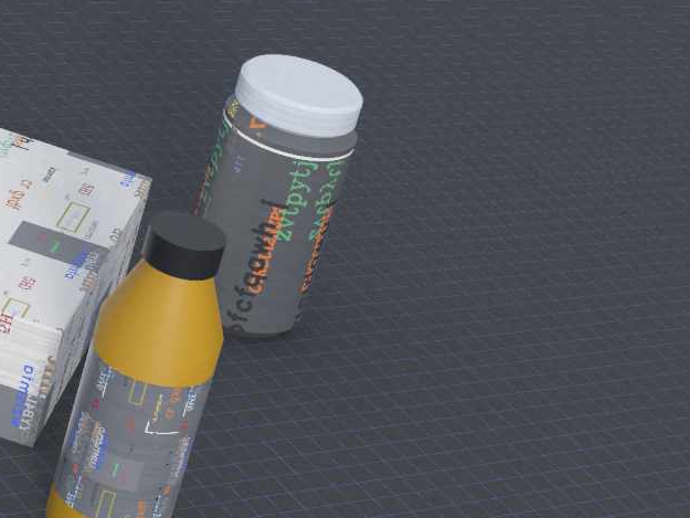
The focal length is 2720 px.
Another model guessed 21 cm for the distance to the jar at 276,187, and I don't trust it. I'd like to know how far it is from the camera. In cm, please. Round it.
122 cm.
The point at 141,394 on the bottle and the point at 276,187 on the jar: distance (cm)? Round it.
21 cm.
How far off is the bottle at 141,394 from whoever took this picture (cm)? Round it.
103 cm.
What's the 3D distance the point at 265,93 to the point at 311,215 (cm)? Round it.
6 cm.
